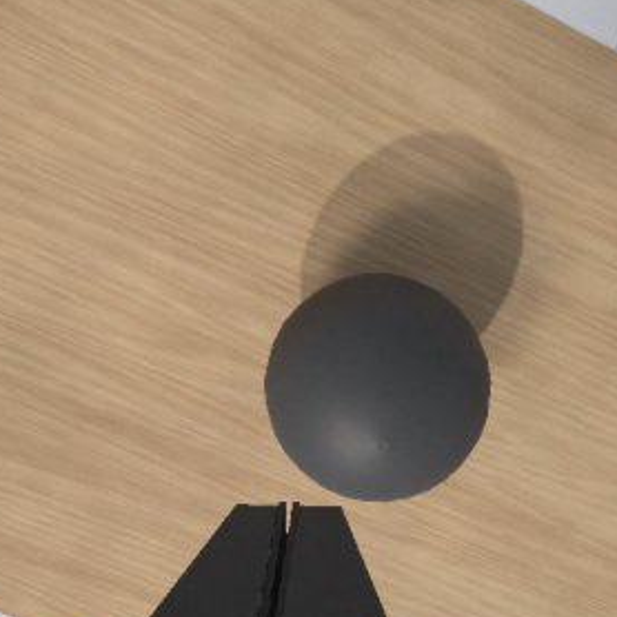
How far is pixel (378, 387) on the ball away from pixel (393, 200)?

6.3 cm

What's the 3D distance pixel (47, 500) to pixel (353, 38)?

17.3 cm

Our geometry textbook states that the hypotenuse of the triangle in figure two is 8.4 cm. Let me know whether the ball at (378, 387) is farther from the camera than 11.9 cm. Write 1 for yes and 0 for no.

1

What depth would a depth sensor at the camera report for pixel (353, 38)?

18.1 cm

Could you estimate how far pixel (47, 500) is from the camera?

23.7 cm

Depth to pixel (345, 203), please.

19.6 cm

